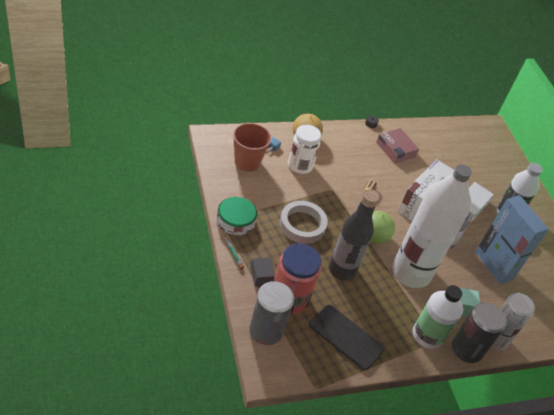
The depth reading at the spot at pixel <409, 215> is 1.6 m.
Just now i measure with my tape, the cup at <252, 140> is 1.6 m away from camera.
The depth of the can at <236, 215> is 1.5 m.
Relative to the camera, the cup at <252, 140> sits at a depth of 1.6 m.
